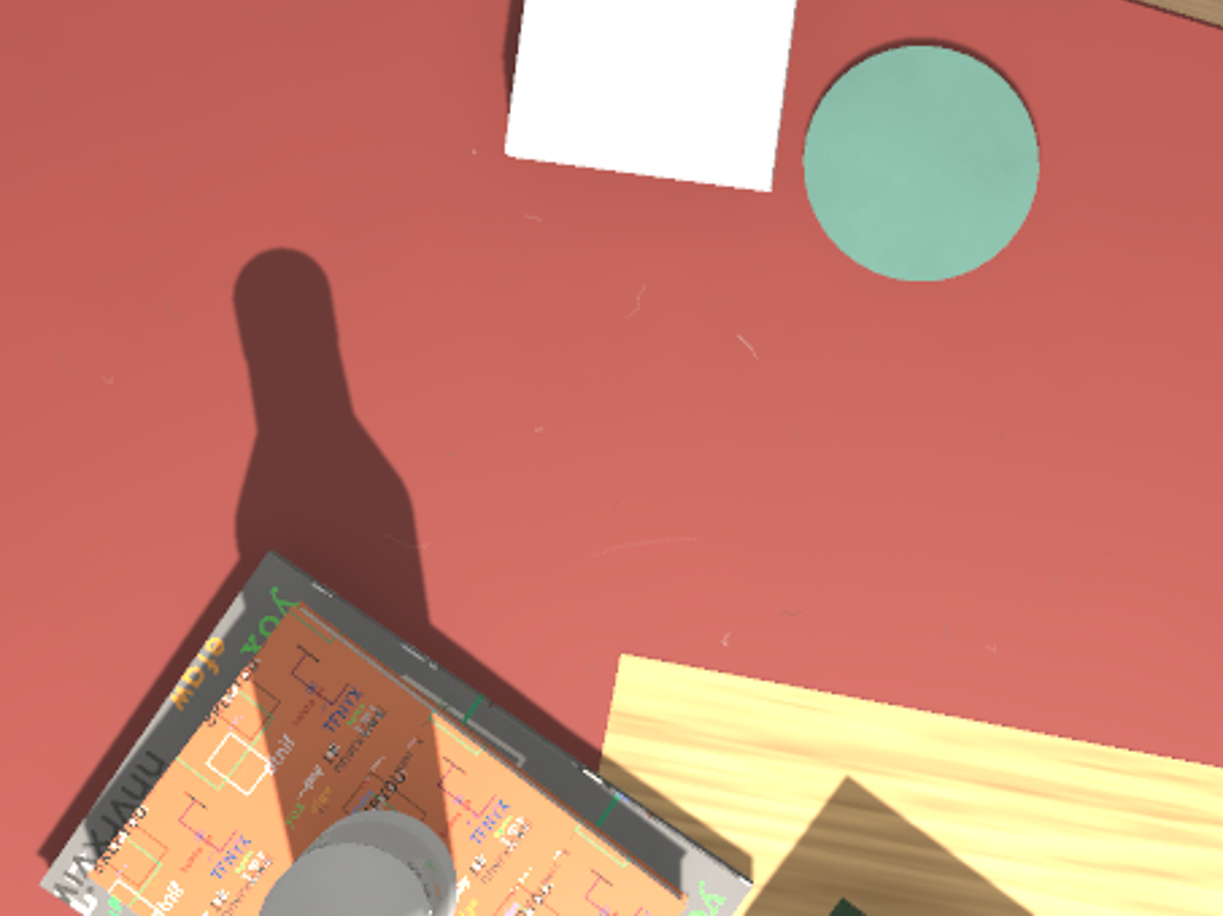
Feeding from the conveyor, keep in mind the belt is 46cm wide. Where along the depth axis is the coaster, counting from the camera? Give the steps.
True size ≈ 9.0 cm
Edge pixels: (805, 163), (1038, 163)
Size in the image = 1038 − 805 = 233 px
Focal length ≈ 4700 px
Distance from the camera = focal length × true size / size in the image = 4700 × 9.0 / 233 = 181.5 cm
